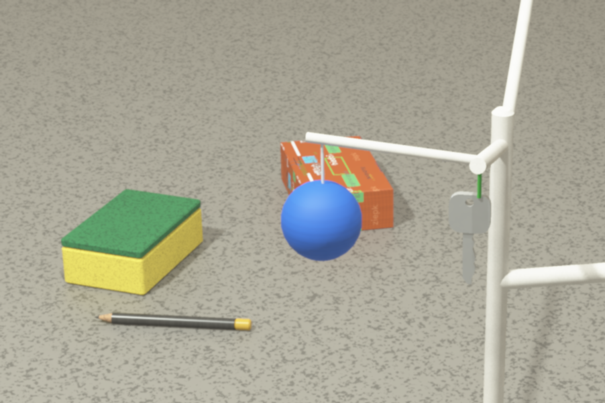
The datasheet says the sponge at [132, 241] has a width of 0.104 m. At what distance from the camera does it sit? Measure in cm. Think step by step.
Real size ~ 10.4 cm (your figure)
Edges: (70, 232), (191, 250)
Size in pixels = sqrt((191 - 70)**2 + (250 - 232)**2) = 122 px
Focal length ~ 1570 px
Depth = focal length * real size / size in pixels = 1570 * 10.4 / 122 = 133.8 cm
